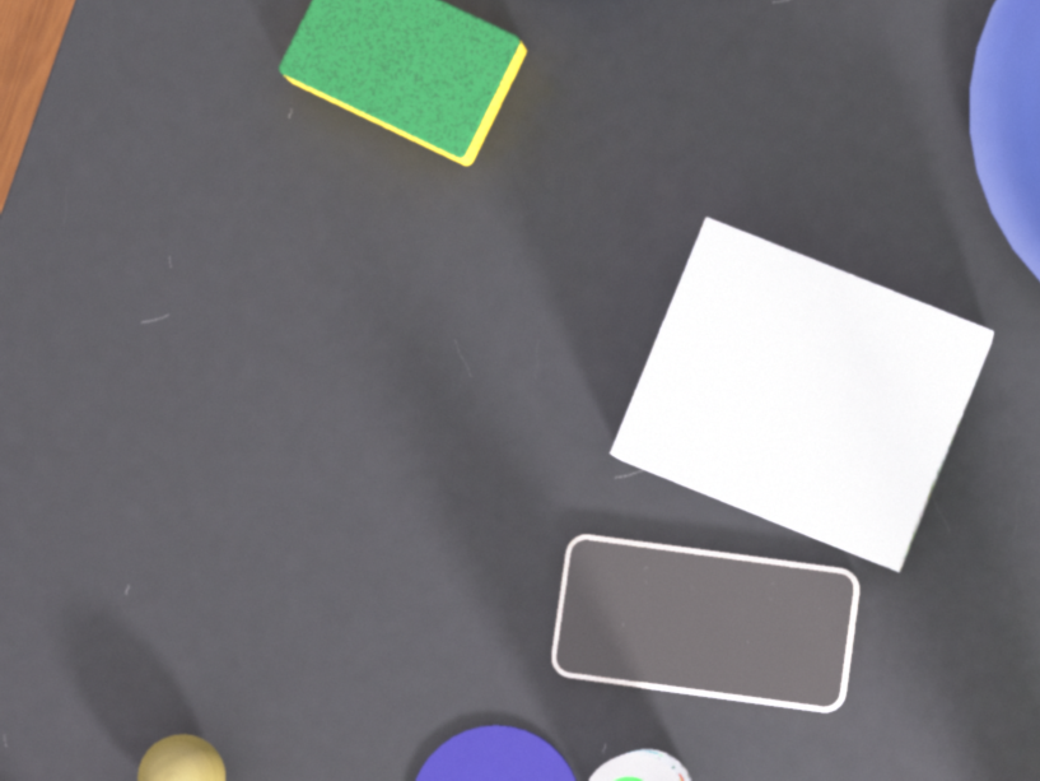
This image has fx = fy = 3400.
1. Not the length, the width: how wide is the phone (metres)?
Approx. 0.07m
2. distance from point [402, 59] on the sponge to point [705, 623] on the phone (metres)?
Approx. 0.32m
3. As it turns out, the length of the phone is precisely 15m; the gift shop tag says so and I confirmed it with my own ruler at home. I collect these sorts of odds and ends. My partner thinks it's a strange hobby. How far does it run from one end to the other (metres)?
About 0.15m, going by the photo. Is 15m a typo?
